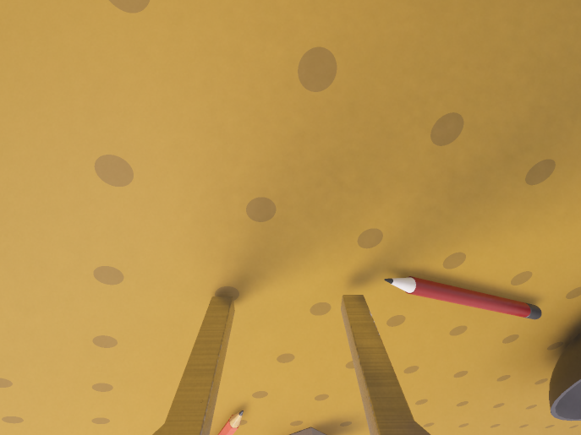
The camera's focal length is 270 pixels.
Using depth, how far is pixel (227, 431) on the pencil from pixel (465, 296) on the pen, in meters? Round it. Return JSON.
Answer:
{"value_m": 0.19}
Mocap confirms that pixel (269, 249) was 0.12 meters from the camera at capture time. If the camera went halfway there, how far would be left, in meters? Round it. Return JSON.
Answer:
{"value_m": 0.06}
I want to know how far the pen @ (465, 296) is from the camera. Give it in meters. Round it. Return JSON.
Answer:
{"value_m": 0.15}
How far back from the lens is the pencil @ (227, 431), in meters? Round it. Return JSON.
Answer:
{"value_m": 0.21}
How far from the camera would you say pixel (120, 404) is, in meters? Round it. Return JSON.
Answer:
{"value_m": 0.18}
